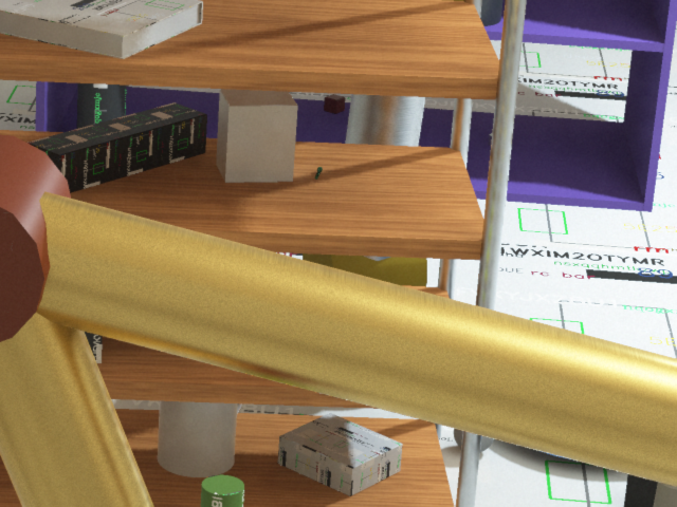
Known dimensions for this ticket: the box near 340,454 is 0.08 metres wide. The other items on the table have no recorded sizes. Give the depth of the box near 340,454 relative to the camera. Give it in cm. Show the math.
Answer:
Actual size = 8.0 cm (as stated)
Edges: (288, 432), (390, 476)
Size in the image = sqrt((390 - 288)**2 + (476 - 432)**2) = 111 px
Focal length ~ 2230 px
Distance = focal length * actual size / size in the image = 2230 * 8.0 / 111 = 160.7 cm
